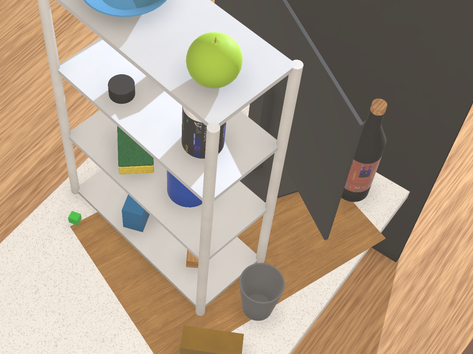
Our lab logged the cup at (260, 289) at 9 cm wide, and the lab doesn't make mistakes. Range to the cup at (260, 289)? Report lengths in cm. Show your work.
Actual span ≈ 9.0 cm (given)
Edges: (240, 292), (283, 292)
Apparent span = 283 − 240 = 43 px
Focal length ≈ 830 px
Distance from the camera = focal length × actual span / apparent span = 830 × 9.0 / 43 = 173.7 cm
